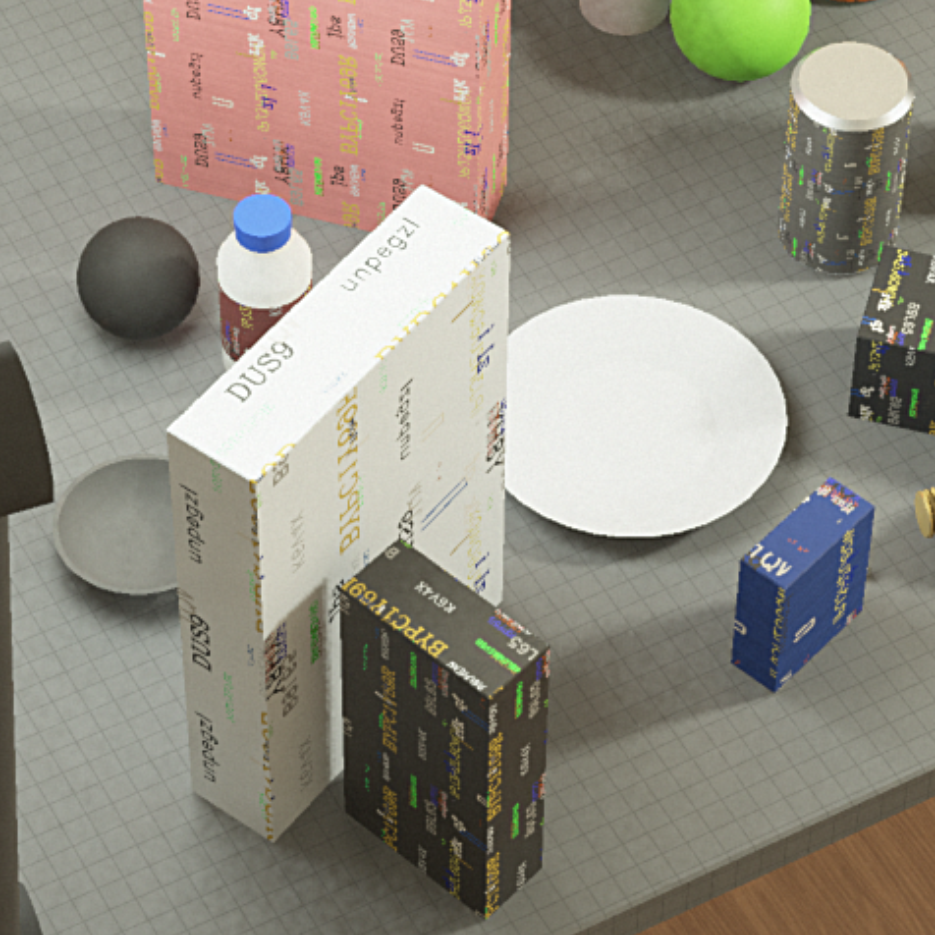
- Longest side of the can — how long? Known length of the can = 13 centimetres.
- 13 centimetres end to end.
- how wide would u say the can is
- 6 centimetres wide.
